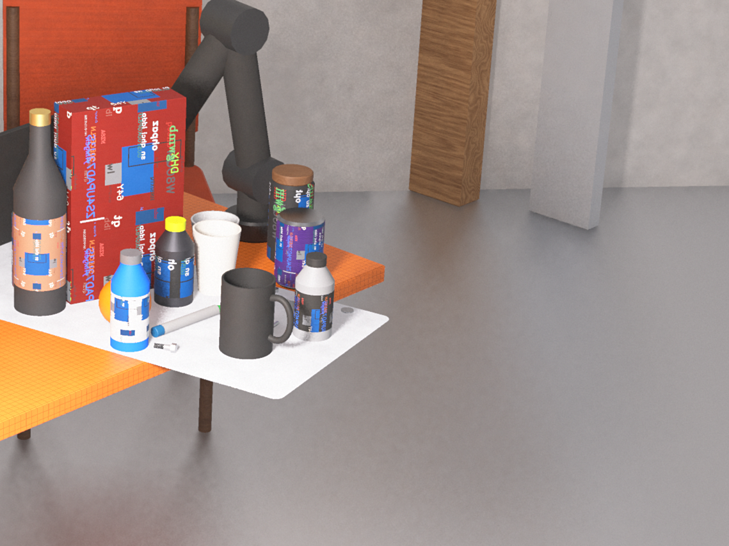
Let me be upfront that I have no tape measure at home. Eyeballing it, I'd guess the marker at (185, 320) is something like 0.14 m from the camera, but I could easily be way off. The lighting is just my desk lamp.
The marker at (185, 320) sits 2.99 m from the camera.
